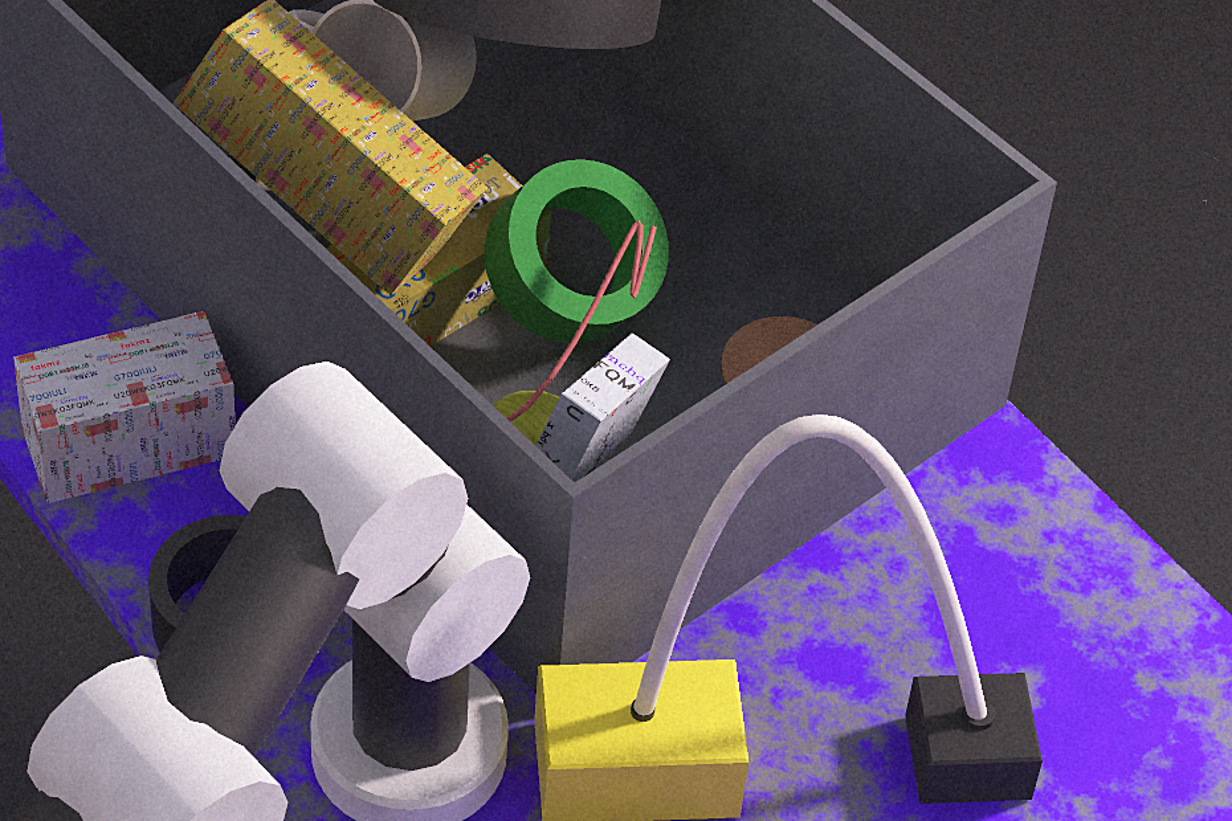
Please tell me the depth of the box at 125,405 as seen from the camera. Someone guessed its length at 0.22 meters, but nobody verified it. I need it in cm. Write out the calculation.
Physical span: about 13.6 cm
Opposite edges: (24, 431), (231, 379)
Span in pixels = sqrt((231 - 24)^2 + (431 - 379)^2) = 213 px
Focal length: about 3350 px
Depth = focal length * physical span / span in pixels = 3350 * 13.6 / 213 = 213.9 cm
